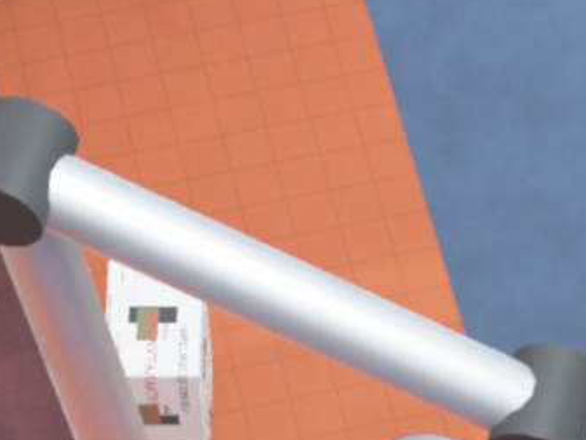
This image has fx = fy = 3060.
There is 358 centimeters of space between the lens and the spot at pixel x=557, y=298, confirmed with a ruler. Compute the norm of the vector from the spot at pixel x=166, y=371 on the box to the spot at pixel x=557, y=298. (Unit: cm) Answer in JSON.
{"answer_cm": 132}

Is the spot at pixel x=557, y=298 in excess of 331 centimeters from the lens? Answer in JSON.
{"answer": true}

